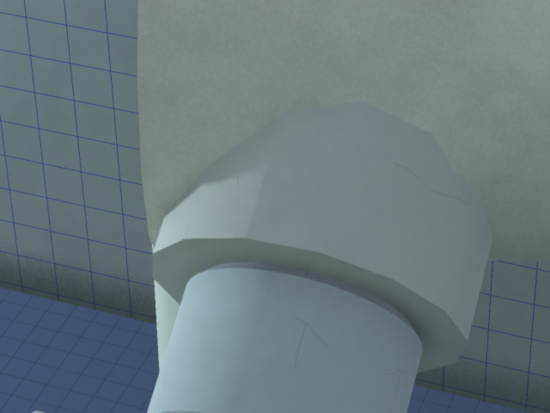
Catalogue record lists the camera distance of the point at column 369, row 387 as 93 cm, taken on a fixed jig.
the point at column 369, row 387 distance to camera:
93 cm.
